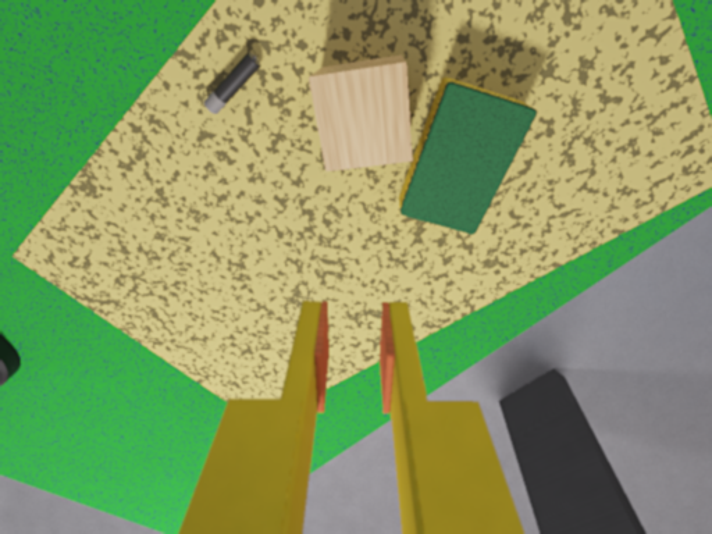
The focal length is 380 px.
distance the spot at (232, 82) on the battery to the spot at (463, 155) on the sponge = 14.9 cm.
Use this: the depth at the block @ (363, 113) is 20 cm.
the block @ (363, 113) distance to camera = 20 cm.
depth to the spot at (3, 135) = 26.9 cm.
